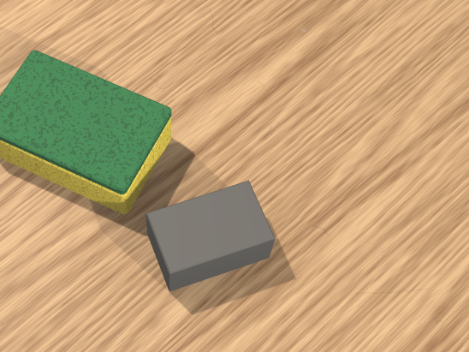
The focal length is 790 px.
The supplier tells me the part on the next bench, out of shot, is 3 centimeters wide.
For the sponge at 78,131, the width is 6 centimeters.
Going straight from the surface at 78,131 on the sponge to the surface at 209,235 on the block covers 9 centimeters.
